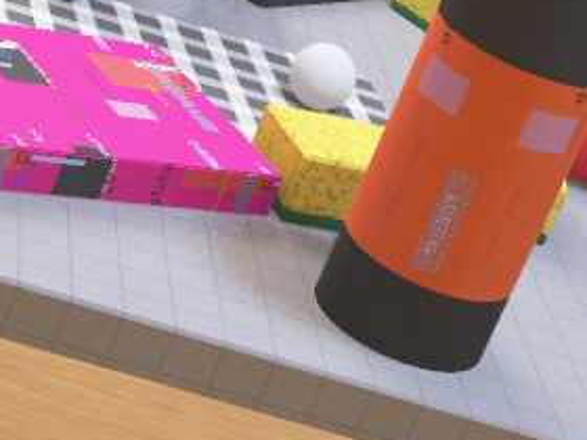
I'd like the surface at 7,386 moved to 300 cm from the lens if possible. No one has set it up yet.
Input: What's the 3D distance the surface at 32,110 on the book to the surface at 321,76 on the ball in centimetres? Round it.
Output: 25
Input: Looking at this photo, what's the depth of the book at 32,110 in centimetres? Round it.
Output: 116
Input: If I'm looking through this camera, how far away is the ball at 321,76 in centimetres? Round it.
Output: 136
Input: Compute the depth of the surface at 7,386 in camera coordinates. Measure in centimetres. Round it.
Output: 242
